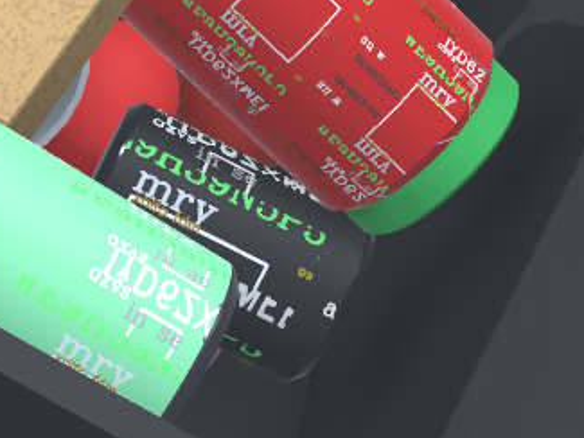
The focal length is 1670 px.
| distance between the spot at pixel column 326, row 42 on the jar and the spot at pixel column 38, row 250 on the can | 17.5 cm |
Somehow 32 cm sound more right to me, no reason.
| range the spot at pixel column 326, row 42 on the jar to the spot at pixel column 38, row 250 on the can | 17.5 cm |
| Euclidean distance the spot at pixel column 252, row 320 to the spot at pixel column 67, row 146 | 15.7 cm |
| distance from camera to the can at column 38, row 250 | 44.7 cm |
